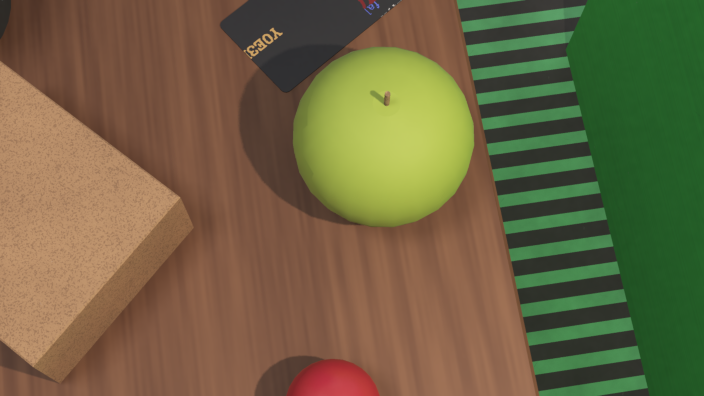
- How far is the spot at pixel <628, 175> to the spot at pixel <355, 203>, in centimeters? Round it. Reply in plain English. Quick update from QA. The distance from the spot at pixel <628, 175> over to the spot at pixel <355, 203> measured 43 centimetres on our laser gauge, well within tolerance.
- 43 centimetres, going by the figure you gave.
